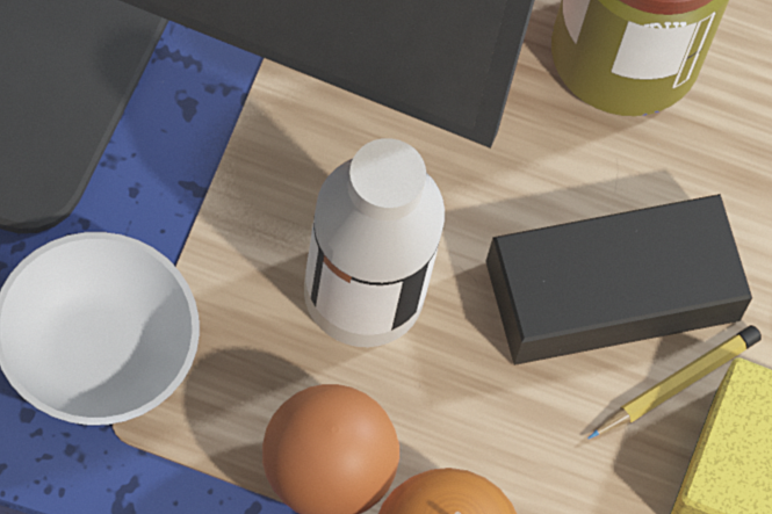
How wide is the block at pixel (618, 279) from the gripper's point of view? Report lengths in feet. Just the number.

0.2

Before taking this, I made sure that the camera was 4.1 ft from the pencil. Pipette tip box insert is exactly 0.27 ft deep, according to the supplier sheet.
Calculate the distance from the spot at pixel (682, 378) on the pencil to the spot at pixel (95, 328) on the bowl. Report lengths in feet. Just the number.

0.8

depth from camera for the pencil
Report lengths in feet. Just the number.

4.1

